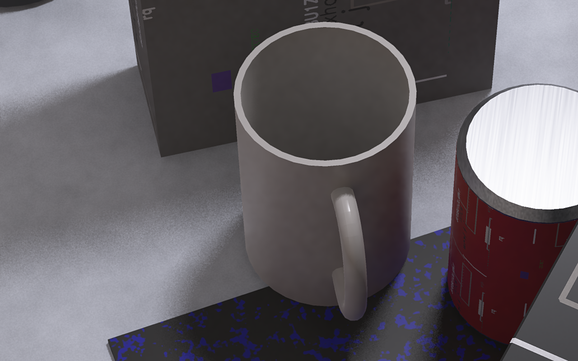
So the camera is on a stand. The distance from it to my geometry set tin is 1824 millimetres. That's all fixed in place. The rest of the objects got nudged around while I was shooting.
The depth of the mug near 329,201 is 891 millimetres.
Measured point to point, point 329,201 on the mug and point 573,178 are 106 millimetres apart.
